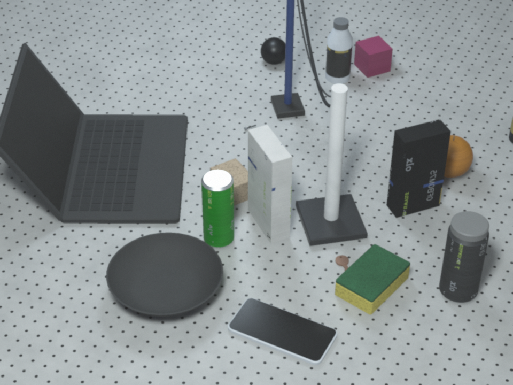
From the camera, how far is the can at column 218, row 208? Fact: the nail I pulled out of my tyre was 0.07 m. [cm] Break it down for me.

Physical size ≈ 5.1 cm
Edges: (202, 209), (233, 208)
Size in the image = √((233 - 202)² + (209 - 208)²) = 31 px
Focal length ≈ 1070 px
Distance = focal length × physical size / size in the image = 1070 × 5.1 / 31 = 176.0 cm
